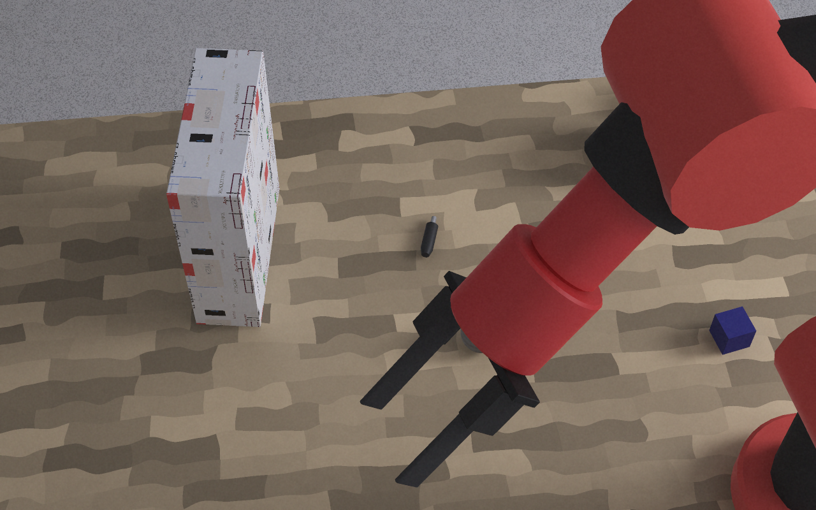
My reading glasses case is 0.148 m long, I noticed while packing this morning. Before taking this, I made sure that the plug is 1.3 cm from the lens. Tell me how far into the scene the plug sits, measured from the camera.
About 1.291 m, going by the photo. Is 1.3 cm a typo?
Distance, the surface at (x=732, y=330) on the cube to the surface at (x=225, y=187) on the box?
0.484 m.
